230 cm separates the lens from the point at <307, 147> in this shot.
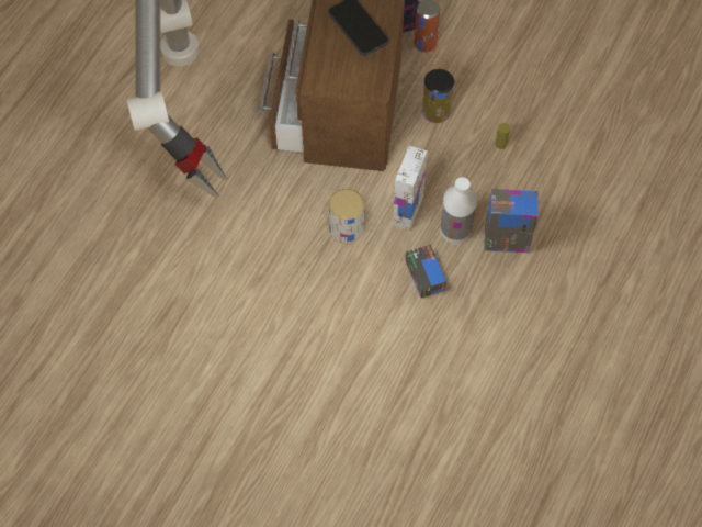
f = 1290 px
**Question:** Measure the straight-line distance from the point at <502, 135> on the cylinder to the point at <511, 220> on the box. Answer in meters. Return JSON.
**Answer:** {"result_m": 0.22}

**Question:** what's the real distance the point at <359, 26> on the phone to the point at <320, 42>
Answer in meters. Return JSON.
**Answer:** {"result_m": 0.07}

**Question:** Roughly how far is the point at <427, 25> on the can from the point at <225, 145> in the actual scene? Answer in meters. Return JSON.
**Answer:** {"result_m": 0.43}

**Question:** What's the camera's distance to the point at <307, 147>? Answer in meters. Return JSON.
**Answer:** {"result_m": 2.3}

